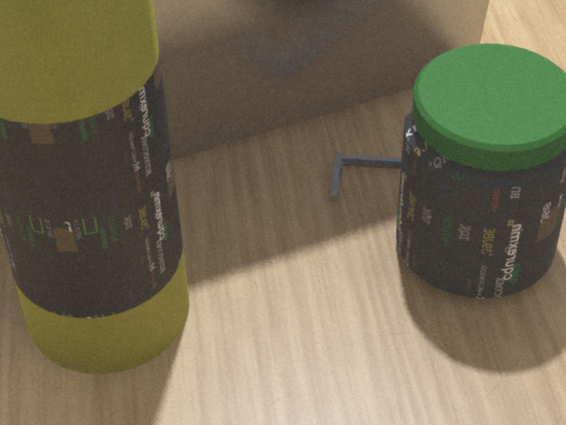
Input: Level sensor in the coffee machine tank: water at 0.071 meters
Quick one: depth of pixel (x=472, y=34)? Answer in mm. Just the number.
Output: 632
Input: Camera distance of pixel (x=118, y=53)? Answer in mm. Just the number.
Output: 403
